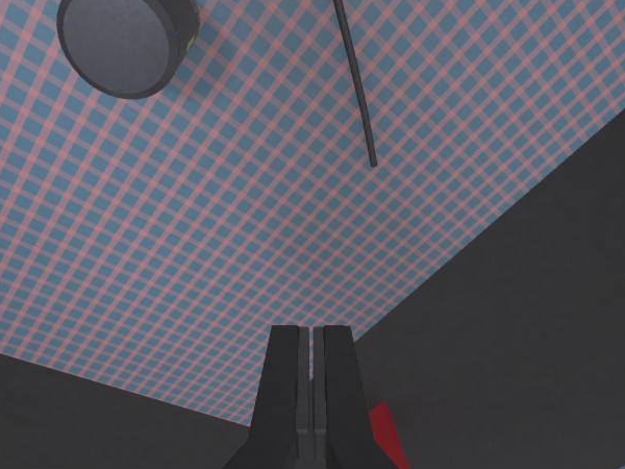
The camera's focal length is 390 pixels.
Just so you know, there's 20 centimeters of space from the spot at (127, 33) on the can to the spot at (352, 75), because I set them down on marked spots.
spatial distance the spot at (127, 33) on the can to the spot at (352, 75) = 20 centimeters
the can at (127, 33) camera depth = 18 centimeters
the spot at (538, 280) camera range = 184 centimeters
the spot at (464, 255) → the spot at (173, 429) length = 173 centimeters
